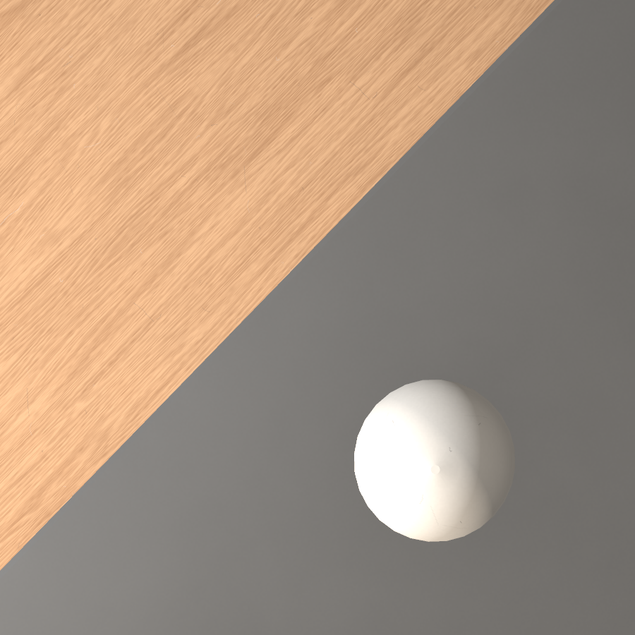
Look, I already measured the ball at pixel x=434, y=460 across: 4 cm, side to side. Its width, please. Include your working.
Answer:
Actual size = 4.0 cm, as given
Answer: 4.0 cm
